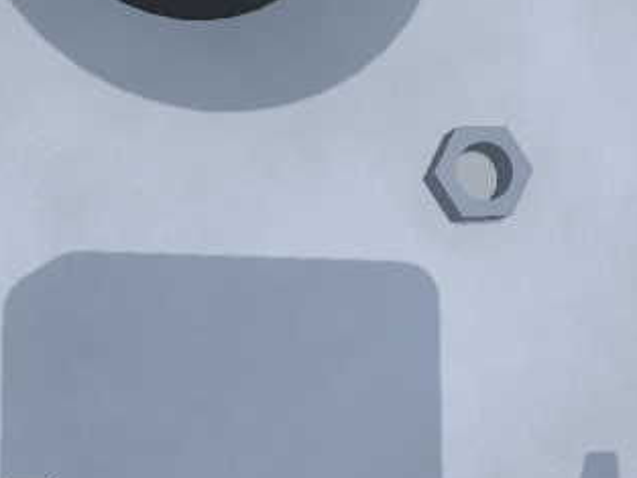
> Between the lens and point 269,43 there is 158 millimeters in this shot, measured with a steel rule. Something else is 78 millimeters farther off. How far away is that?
That comes to 236 millimeters.
